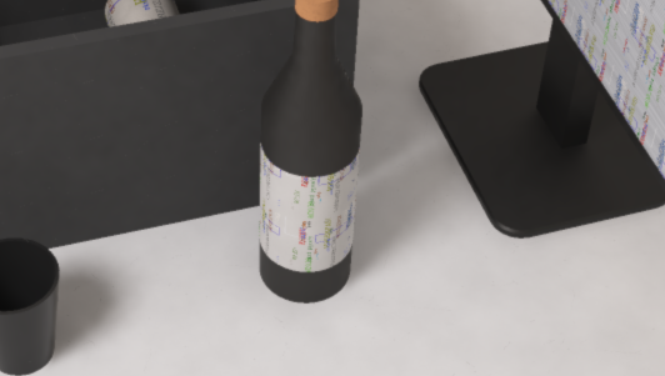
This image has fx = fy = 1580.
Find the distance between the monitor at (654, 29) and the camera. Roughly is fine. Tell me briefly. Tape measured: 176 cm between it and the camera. The camera is separated from the monitor at (654, 29) by 176 cm.
